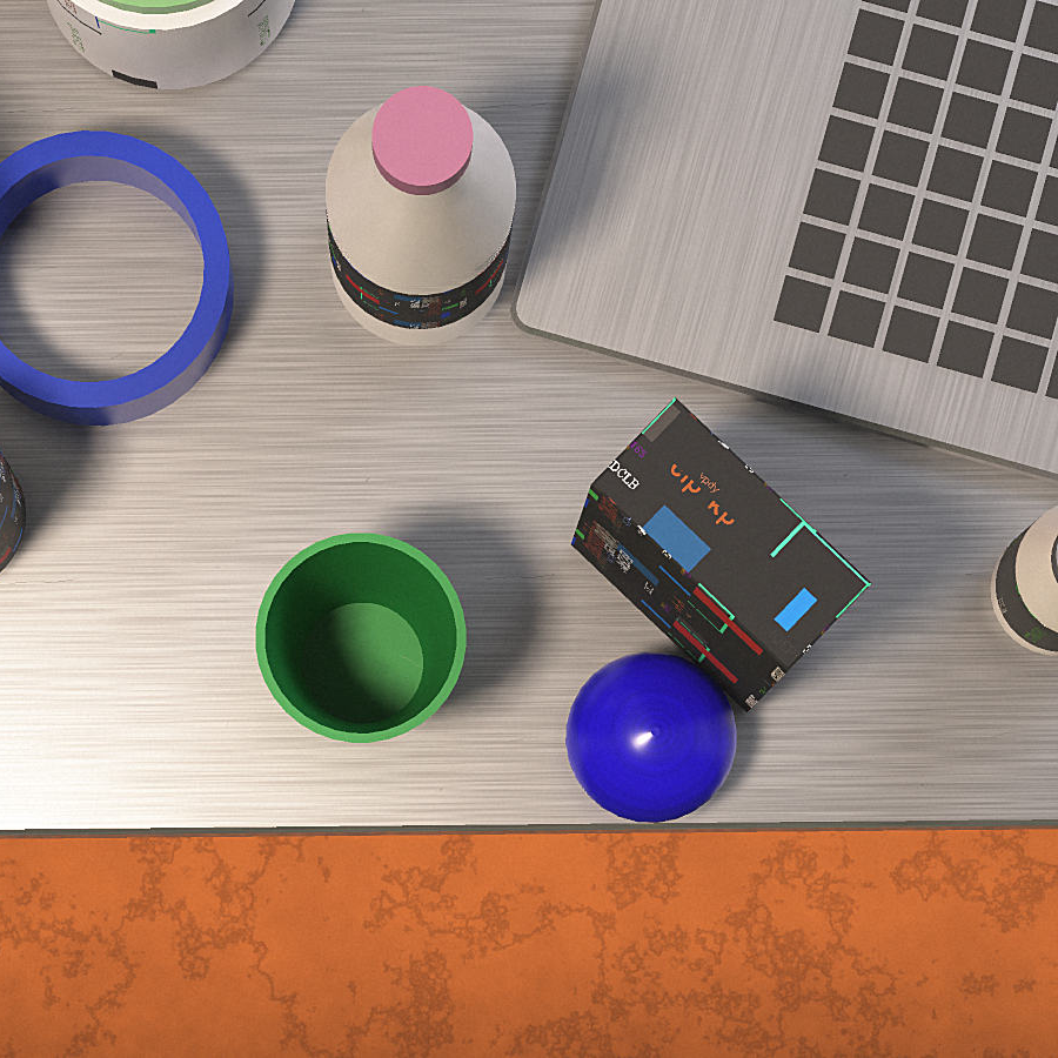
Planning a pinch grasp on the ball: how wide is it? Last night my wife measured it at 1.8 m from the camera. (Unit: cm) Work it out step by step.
Depth = 180.0 cm, as given
Opposite edges: (575, 699), (727, 775)
Size in the image = √((727 − 575)² + (775 − 699)²) = 170 px
Focal length ≈ 5140 px
Physical size = depth × size in the image / focal length = 180.0 × 170 / 5140 = 6.0 cm
